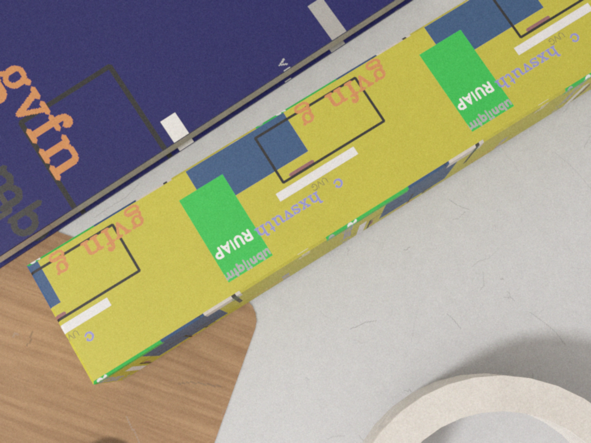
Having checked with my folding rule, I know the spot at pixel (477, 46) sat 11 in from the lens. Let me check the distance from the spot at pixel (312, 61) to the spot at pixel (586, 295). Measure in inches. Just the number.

5.8

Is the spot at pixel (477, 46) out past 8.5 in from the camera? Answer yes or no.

yes

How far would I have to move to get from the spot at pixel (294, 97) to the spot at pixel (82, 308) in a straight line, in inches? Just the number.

4.9

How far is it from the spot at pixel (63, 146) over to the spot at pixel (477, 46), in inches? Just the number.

6.5

